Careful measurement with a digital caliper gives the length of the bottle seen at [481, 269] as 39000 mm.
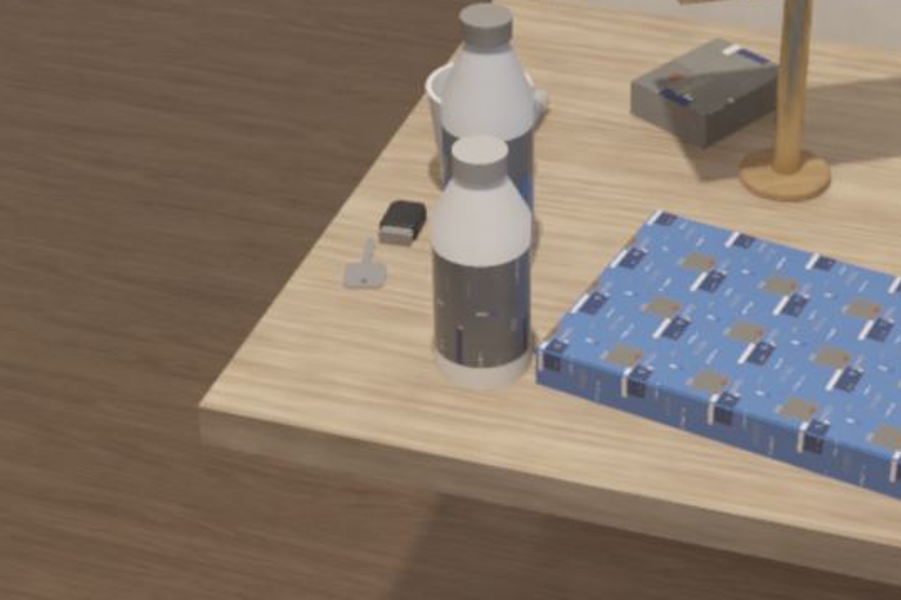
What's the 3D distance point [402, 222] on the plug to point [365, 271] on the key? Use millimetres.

Roughly 46 mm.

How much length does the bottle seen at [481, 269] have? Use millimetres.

About 147 mm, going by the photo. Is 39000 mm a typo?

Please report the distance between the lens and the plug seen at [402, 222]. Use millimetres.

Around 1244 mm.

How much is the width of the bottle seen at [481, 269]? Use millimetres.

Maybe 53 mm.

